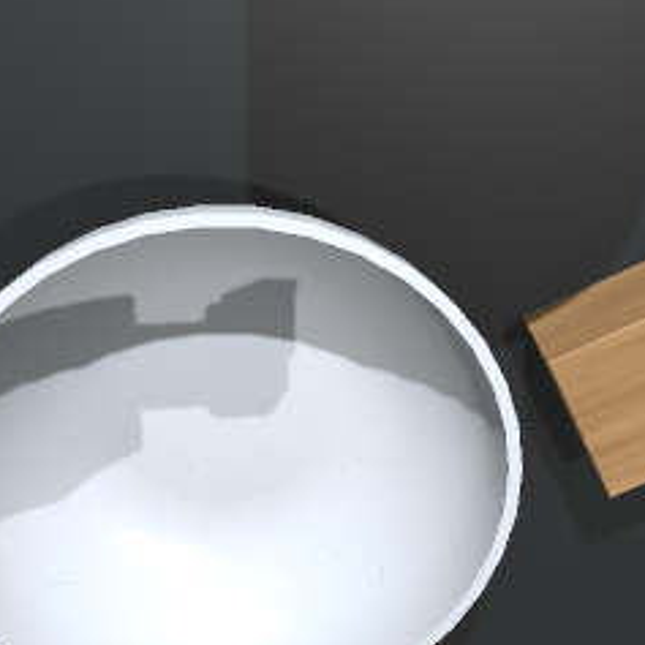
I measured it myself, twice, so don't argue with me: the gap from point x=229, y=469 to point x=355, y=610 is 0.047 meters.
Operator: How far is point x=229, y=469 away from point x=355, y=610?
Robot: A straight line from point x=229, y=469 to point x=355, y=610 would be 0.047 meters long.
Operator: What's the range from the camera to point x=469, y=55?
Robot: Seen from the camera, point x=469, y=55 lies at a depth of 0.258 meters.
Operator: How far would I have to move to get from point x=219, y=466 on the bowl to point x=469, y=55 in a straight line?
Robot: Straight-line distance, point x=219, y=466 on the bowl to point x=469, y=55: 0.121 meters.
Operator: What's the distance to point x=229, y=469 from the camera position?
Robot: The distance between the lens and point x=229, y=469 is 0.3 meters.
